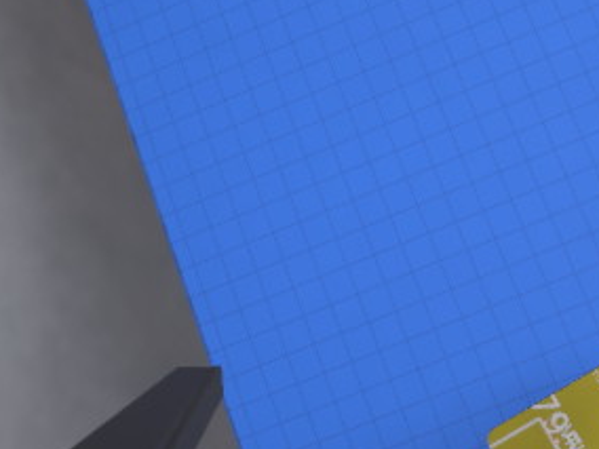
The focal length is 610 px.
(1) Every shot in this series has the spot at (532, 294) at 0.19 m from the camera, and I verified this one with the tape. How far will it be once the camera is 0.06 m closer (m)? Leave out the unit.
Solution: 0.13
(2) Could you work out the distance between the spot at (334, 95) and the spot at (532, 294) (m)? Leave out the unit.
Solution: 0.093
